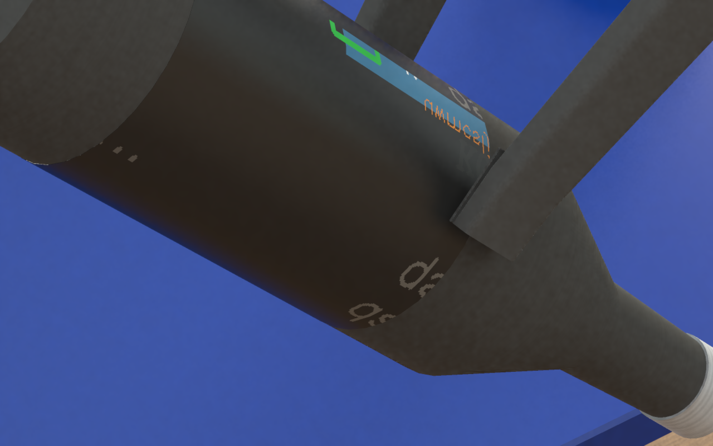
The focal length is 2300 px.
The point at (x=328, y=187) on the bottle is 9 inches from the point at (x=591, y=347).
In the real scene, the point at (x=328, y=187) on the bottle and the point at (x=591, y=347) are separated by 9 inches, point to point.
